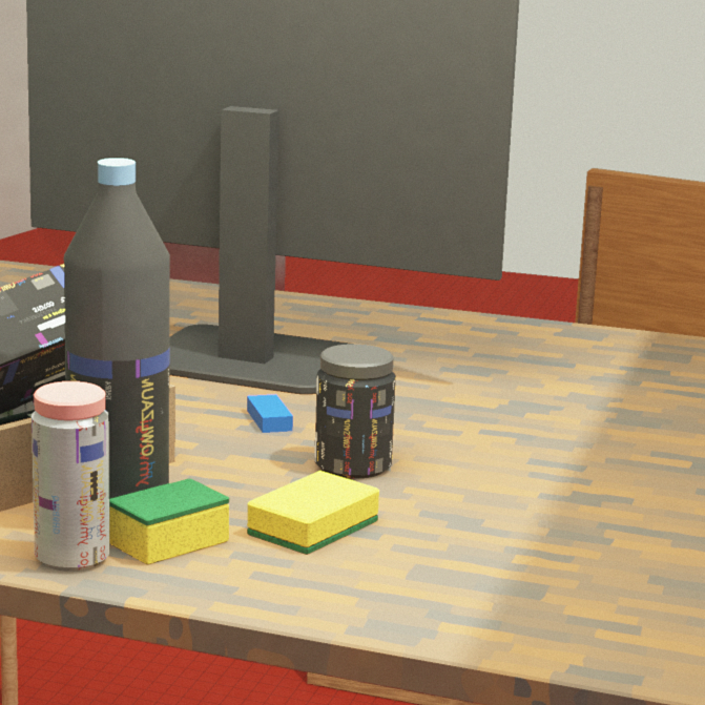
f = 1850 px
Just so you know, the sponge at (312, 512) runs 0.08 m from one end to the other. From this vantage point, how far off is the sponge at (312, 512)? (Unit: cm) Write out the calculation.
Actual span ≈ 8.0 cm (from the question)
Edges: (256, 537), (372, 487)
Span in pixels = √((372 − 256)² + (537 − 487)²) = 126 px
Depth = focal length × actual span / span in pixels = 1850 × 8.0 / 126 = 117.5 cm
